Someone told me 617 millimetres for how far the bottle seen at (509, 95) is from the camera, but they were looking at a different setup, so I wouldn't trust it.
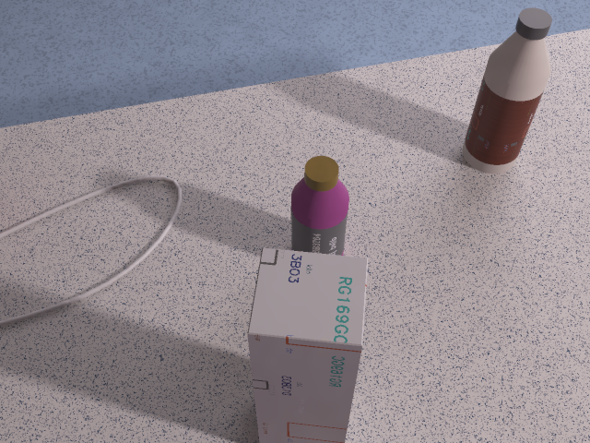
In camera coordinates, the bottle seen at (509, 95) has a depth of 692 millimetres.
